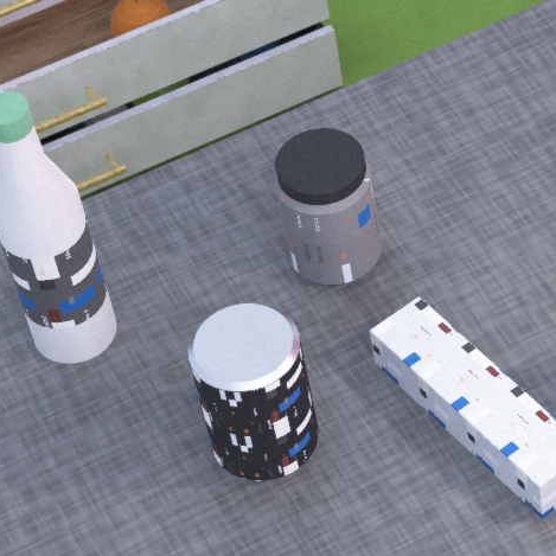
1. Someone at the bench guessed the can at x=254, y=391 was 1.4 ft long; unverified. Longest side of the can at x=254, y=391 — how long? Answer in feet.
0.4 ft
